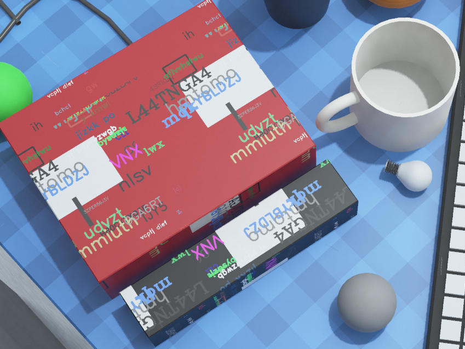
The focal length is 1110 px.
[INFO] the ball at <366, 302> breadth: 47 mm
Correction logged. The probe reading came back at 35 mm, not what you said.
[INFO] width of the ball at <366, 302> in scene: 35 mm
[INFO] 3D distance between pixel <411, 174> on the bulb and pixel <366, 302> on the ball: 92 mm
